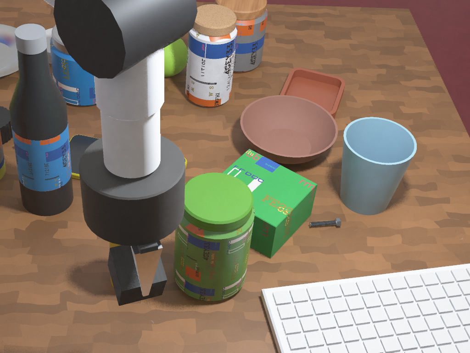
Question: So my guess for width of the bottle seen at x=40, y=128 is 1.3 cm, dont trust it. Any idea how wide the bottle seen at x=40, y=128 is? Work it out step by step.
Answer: Depth ≈ 83.4 cm
Edge pixels: (11, 122), (67, 116)
Apparent span = sqrt((67 - 11)^2 + (122 - 116)^2) = 56 px
Focal length ≈ 780 px
Actual span = depth * apparent span / focal length = 83.4 * 56 / 780 = 6.0 cm
